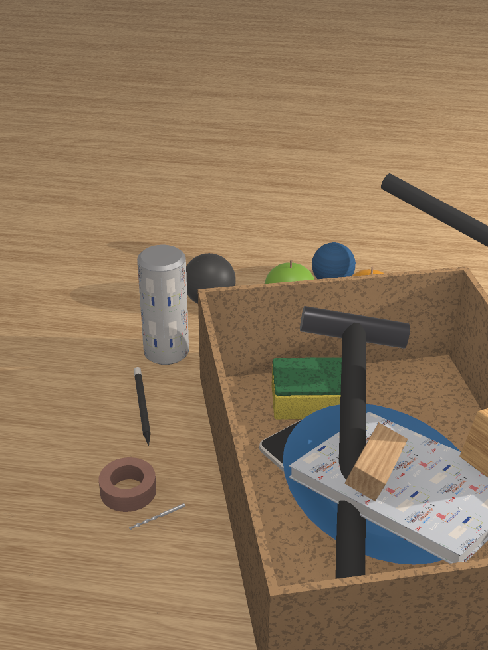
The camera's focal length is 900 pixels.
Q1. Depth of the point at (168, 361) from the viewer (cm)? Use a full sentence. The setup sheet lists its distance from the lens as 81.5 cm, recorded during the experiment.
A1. The z-distance from the camera to the point at (168, 361) is 81.5 cm.

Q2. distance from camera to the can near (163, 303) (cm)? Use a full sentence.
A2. The can near (163, 303) is at a depth of 77.8 cm.

